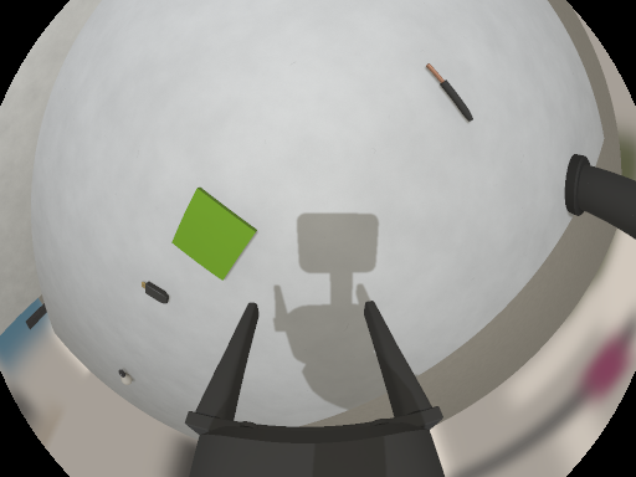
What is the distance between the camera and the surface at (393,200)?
Approximately 151 mm.
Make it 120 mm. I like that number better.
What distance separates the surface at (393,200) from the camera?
Approximately 151 mm.
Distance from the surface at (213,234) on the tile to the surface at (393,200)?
Approximately 139 mm.
